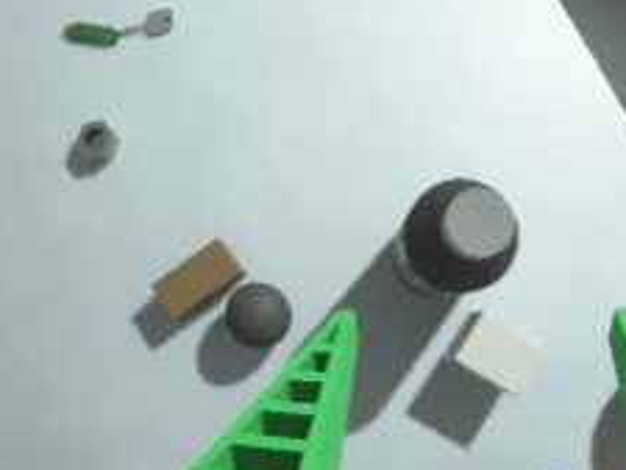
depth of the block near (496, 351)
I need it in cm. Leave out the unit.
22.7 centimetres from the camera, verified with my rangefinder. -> 22.7
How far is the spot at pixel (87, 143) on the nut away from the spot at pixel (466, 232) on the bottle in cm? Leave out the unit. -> 19.3
